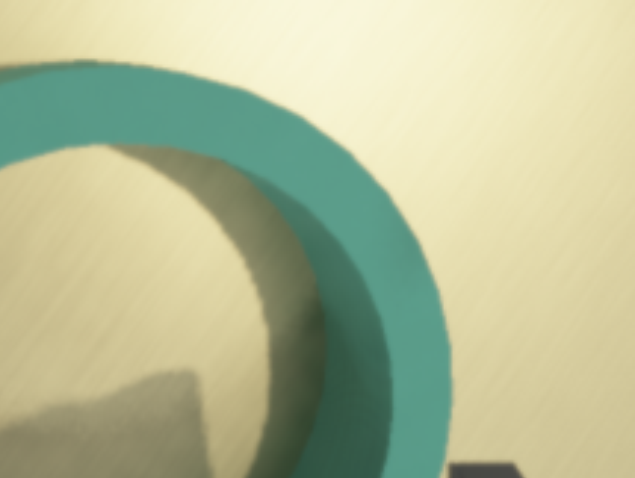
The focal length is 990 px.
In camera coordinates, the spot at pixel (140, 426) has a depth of 15.2 centimetres.
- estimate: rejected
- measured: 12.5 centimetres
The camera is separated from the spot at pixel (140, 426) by 12.5 centimetres.
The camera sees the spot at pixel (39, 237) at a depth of 11.5 centimetres.
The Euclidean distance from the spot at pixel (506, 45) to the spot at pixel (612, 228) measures 3.2 centimetres.
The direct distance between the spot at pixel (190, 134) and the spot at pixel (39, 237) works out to 2.8 centimetres.
